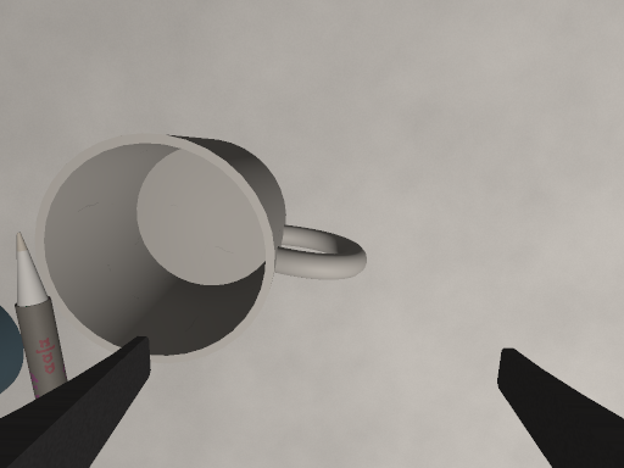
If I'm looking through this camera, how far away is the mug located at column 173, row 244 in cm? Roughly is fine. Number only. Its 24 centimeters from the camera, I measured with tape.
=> 24
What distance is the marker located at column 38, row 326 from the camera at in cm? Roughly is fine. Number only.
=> 24
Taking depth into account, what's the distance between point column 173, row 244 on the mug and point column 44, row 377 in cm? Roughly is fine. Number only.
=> 11
